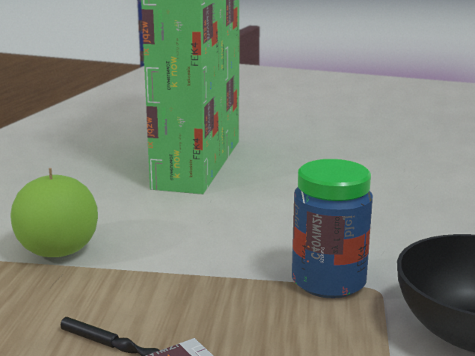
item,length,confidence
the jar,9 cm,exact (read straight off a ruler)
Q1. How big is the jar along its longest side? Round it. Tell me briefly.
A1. It's 9 cm, as stated.

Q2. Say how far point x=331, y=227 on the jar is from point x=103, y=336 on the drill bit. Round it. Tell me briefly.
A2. It comes to 15 cm.

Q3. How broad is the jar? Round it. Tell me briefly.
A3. 5 cm

